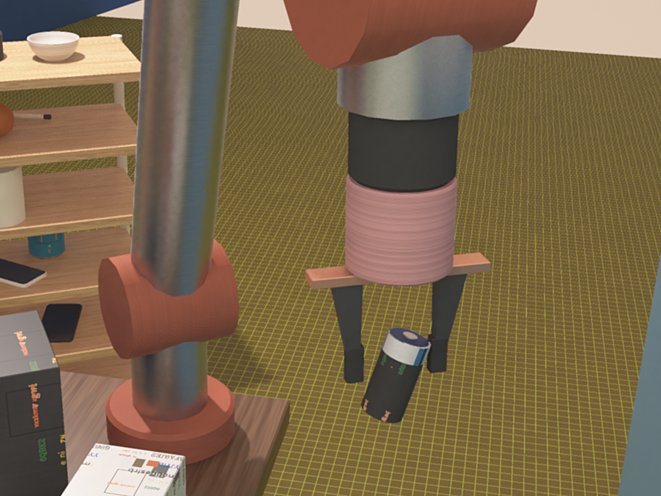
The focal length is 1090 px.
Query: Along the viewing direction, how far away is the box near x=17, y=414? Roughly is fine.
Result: 85 centimeters.
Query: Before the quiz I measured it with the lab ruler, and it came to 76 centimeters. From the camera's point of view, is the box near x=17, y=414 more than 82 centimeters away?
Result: Nope.
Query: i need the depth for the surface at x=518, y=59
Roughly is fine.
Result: 449 centimeters.
